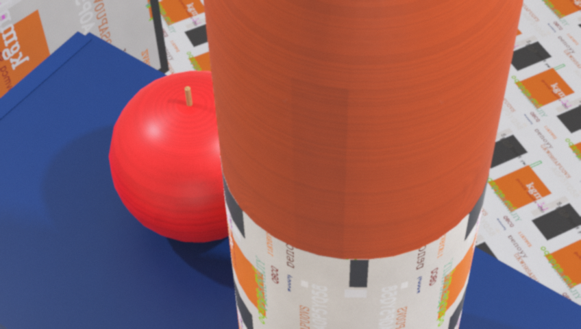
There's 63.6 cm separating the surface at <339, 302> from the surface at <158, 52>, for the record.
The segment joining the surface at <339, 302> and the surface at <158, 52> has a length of 63.6 cm.
